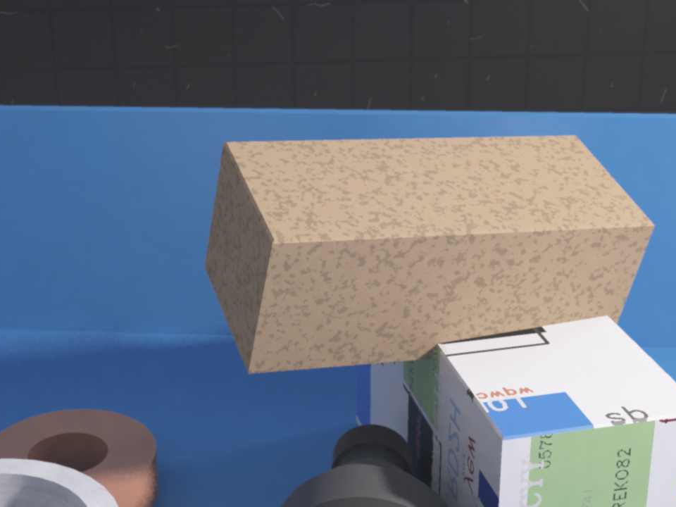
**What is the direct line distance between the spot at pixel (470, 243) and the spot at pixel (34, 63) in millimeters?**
649

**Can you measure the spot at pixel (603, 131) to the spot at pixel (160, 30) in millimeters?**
483

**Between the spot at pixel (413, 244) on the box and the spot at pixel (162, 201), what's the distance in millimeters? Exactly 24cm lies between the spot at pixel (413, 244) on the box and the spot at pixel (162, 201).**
240

